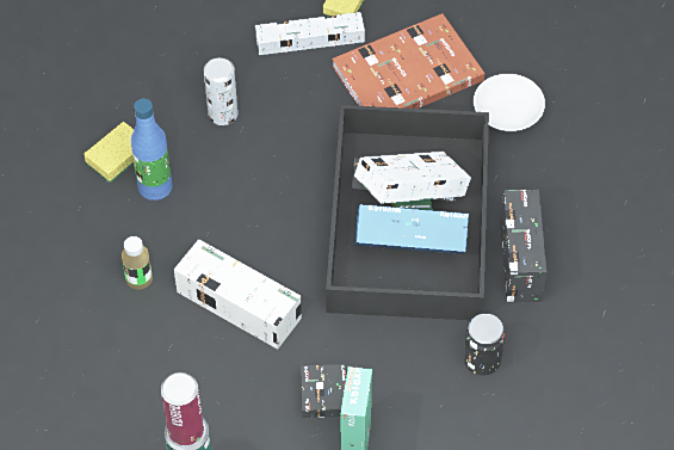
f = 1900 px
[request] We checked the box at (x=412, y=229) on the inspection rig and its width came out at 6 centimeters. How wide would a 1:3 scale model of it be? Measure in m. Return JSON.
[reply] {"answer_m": 0.02}
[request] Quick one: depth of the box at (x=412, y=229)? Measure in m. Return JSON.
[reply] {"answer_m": 2.81}
